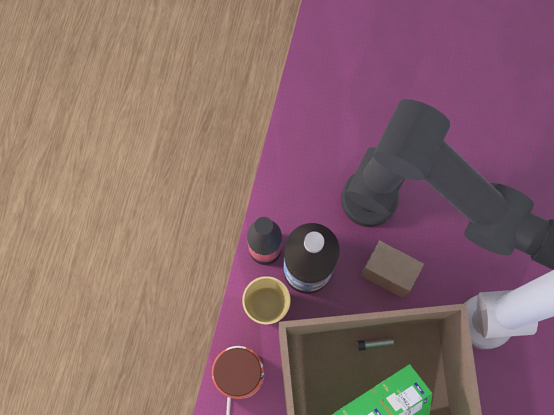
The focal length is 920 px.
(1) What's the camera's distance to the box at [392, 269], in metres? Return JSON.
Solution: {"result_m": 1.59}
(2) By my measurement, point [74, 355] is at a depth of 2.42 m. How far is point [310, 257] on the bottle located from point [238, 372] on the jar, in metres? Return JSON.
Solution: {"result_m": 0.27}
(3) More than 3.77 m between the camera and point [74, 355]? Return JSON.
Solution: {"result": false}
